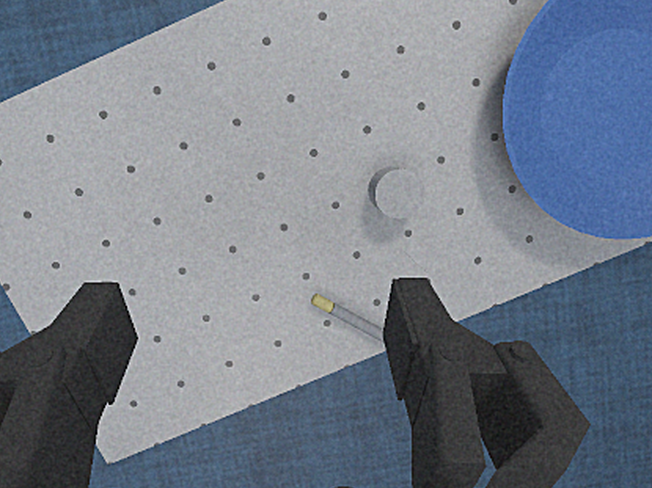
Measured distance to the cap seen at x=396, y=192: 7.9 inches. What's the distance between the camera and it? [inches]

7.9 inches

